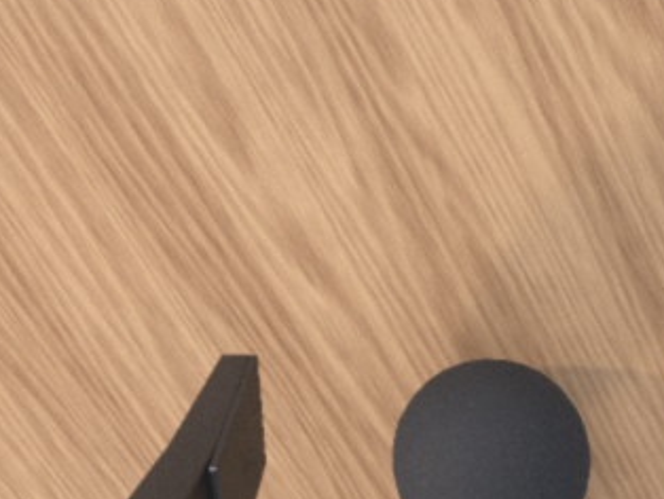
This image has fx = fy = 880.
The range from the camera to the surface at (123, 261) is 323 mm.
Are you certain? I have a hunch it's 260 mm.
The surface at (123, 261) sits 323 mm from the camera.
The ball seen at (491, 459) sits 260 mm from the camera.
